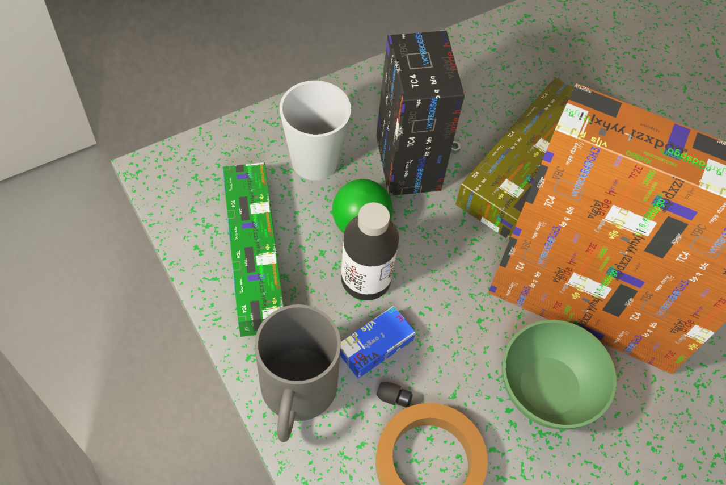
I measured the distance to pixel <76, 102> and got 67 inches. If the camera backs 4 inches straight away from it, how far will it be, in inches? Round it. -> 71 inches.
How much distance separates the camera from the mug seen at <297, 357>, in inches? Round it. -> ~30 inches.
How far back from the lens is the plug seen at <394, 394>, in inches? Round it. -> ~29 inches.
